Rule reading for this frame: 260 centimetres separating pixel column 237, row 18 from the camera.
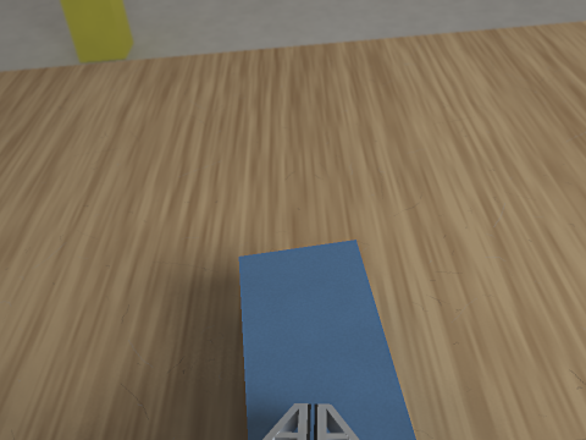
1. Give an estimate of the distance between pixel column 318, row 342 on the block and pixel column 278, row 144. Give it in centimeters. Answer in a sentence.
I get 15.7 centimetres.
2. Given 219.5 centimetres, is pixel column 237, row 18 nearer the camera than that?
No
